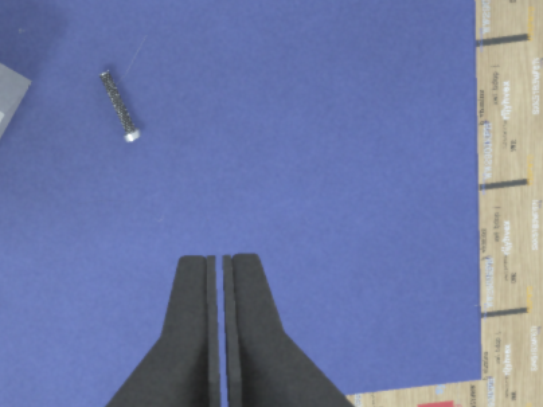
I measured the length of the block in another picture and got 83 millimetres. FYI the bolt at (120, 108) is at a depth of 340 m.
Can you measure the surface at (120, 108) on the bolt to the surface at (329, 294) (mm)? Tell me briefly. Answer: They're about 131 millimetres apart.
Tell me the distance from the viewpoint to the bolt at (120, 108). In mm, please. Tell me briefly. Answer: That 340 m doesn't fit this picture. I'd estimate 343 millimetres.
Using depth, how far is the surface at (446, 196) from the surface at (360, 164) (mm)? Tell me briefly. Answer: Roughly 42 millimetres.
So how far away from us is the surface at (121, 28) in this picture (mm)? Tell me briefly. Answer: Maybe 336 millimetres.
